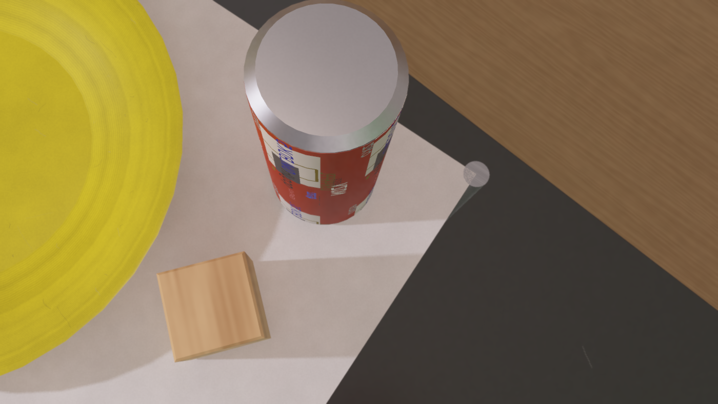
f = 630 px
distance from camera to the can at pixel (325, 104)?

~19.6 centimetres

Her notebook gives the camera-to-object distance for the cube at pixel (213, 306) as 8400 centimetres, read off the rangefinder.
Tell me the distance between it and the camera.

8400 centimetres can't be right. It looks like about 27.3 centimetres.

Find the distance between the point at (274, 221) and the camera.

~32.3 centimetres

